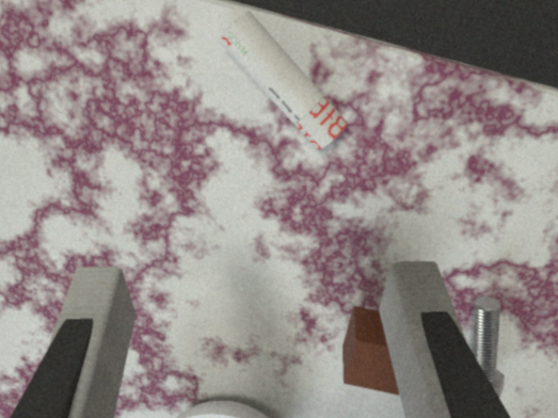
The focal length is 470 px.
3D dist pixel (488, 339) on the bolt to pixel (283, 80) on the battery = 16.7 centimeters
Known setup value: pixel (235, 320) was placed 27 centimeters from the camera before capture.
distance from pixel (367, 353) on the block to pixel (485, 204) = 9.2 centimeters
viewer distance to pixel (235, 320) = 27 centimeters
